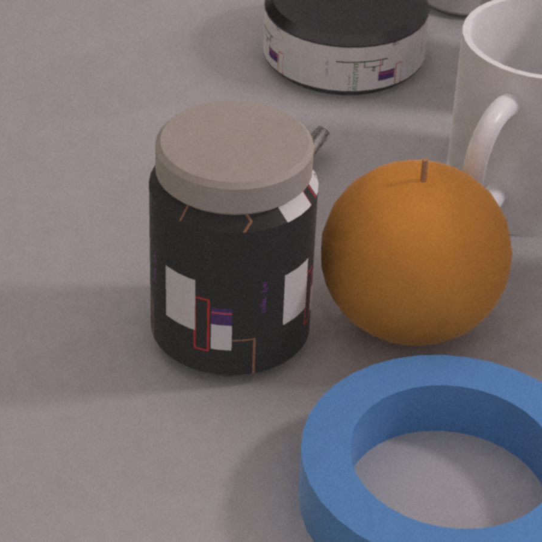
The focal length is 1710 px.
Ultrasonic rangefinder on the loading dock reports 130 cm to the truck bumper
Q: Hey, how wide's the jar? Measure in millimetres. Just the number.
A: 65
